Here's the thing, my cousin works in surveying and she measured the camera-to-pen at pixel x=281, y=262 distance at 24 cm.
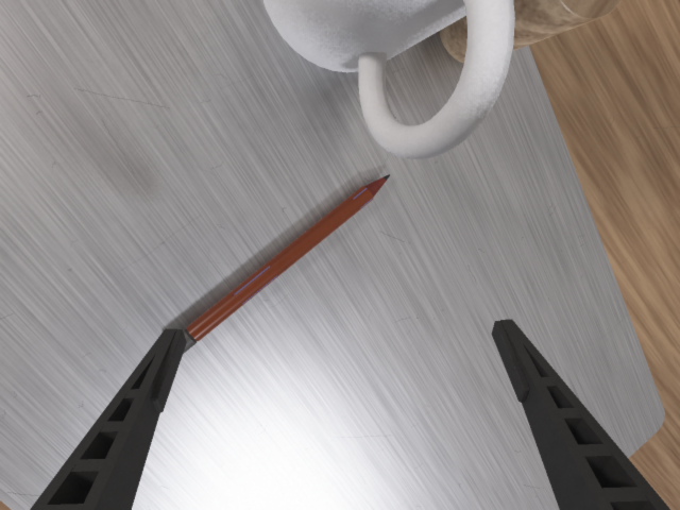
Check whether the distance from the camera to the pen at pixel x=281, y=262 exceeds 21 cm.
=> Yes
